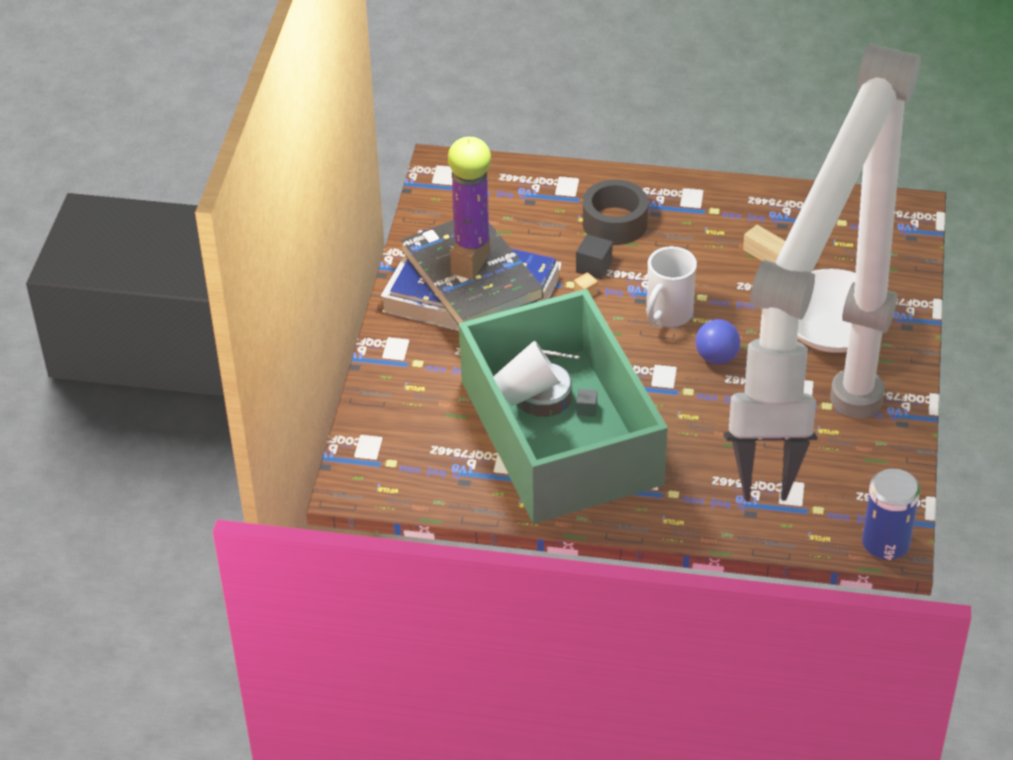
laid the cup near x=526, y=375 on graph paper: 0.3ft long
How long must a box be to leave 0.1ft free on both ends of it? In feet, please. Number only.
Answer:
0.5
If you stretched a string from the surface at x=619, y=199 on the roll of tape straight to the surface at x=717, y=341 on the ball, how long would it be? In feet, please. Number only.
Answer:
1.4
